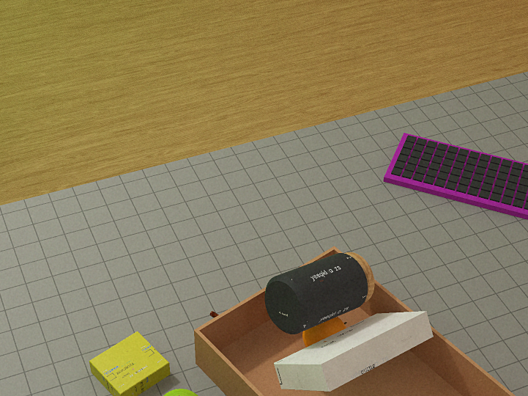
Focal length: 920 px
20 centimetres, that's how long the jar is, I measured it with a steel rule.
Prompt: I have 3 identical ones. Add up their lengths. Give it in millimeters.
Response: 600 millimetres

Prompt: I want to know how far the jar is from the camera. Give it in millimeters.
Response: 1524 millimetres

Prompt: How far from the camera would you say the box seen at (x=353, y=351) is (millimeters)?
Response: 1462 millimetres

